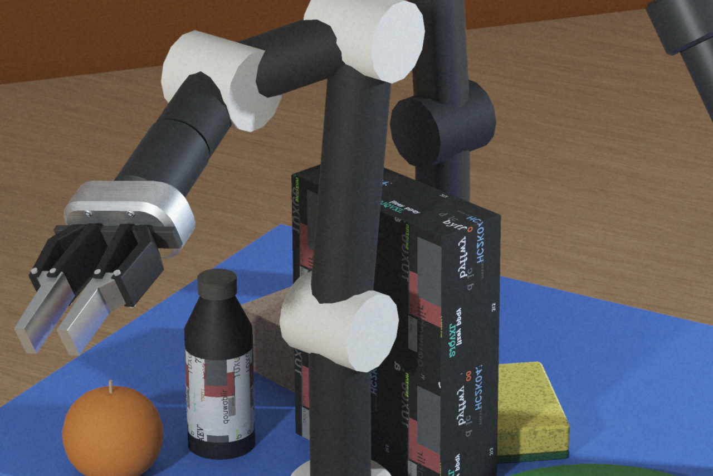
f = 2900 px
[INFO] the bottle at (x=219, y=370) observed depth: 222 centimeters
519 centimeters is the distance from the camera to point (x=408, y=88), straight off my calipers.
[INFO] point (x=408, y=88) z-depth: 519 centimeters
